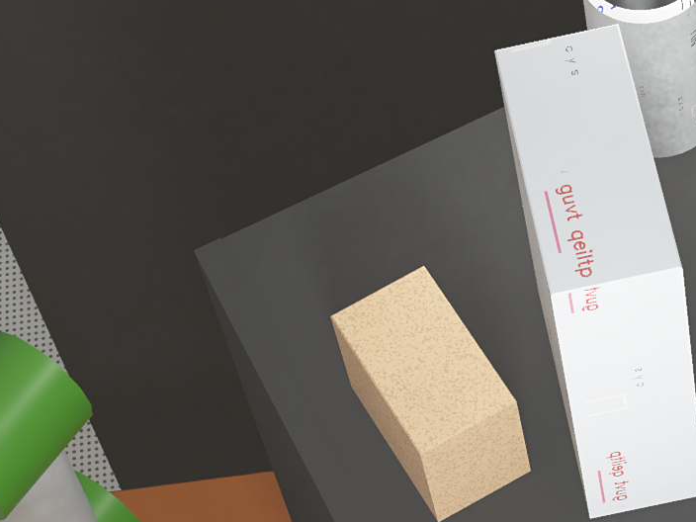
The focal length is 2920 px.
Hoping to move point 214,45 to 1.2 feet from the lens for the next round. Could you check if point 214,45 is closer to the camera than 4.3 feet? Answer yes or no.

No

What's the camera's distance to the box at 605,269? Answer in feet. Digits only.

4.1

